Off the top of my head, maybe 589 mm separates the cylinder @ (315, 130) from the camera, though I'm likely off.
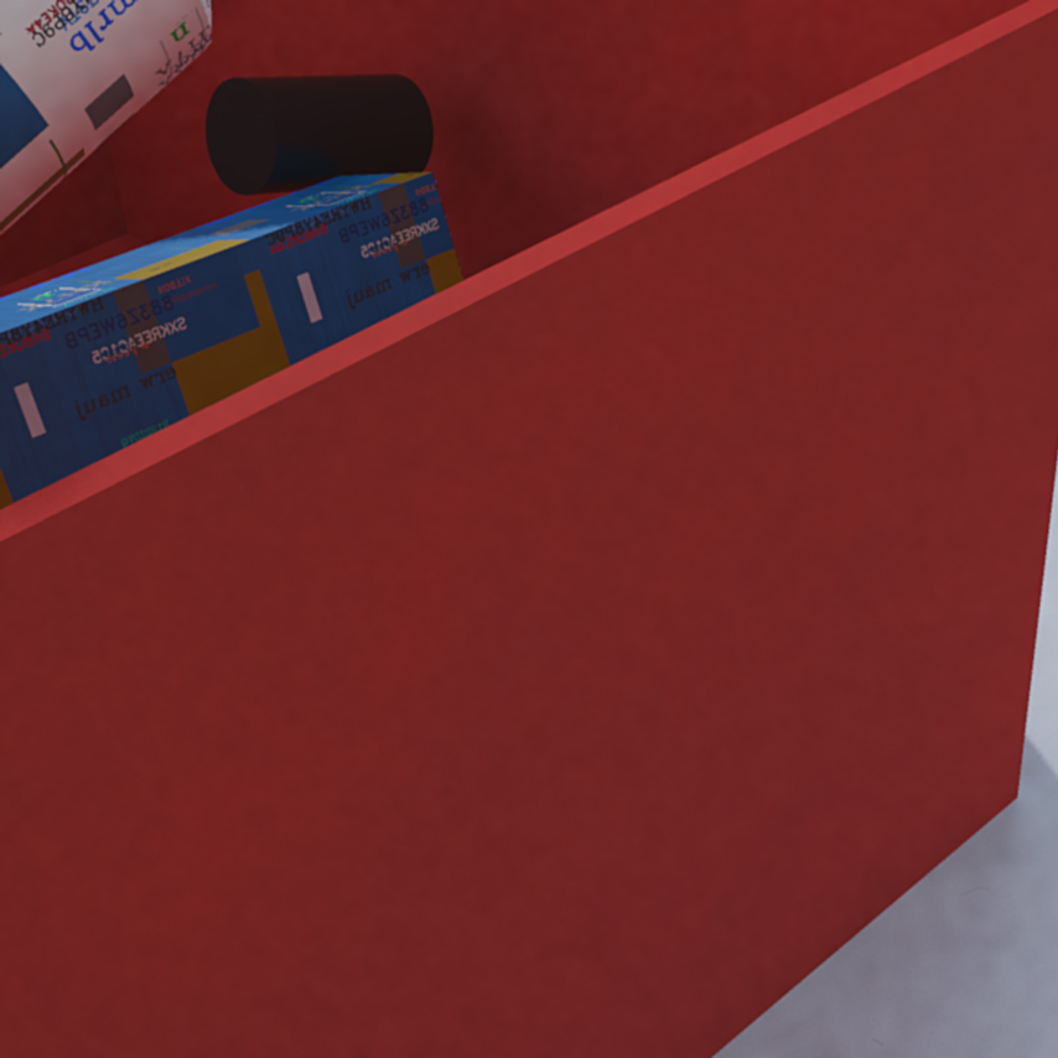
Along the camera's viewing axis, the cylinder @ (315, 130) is 490 mm out.
